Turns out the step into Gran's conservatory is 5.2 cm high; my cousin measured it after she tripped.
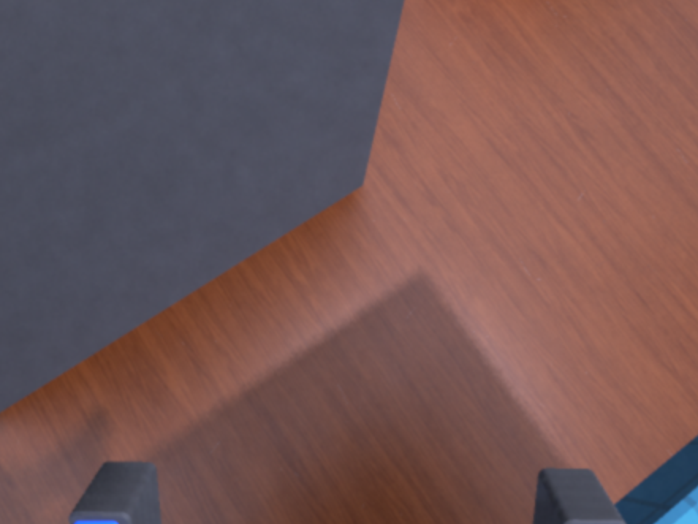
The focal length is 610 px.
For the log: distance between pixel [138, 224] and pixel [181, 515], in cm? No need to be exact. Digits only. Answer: 49
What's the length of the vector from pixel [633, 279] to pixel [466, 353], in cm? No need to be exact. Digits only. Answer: 32
